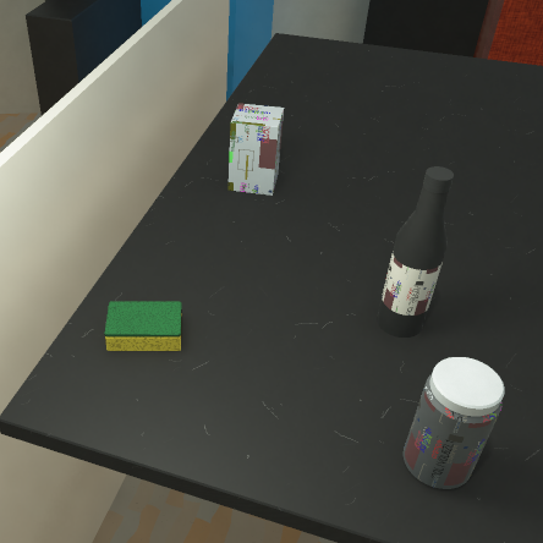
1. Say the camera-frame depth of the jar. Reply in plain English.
The depth at the jar is 66 cm.
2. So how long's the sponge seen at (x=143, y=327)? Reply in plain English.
The overall length of the sponge seen at (x=143, y=327) works out to 10 cm.
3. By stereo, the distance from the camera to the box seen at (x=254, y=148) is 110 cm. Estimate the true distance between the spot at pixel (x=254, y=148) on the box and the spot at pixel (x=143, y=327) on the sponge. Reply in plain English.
From the spot at pixel (x=254, y=148) on the box to the spot at pixel (x=143, y=327) on the sponge it is 40 cm.
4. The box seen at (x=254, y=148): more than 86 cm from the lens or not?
Yes.
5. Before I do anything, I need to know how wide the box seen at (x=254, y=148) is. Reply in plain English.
The span of the box seen at (x=254, y=148) from edge to edge is 8 cm.
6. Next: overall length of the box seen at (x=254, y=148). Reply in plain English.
The span of the box seen at (x=254, y=148) along its longest direction is 14 cm.
